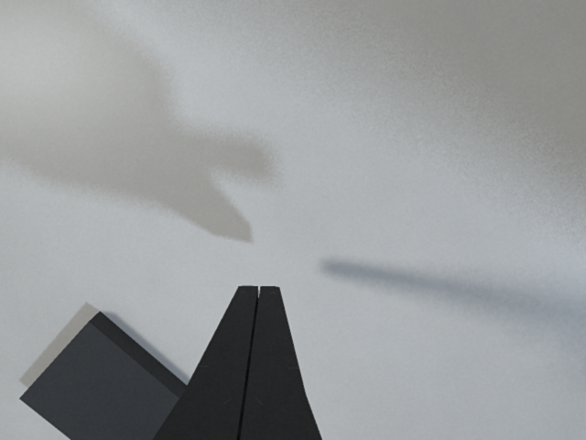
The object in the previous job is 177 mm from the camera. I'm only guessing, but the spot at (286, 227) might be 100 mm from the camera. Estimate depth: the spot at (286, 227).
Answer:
Roughly 133 mm from the viewpoint.
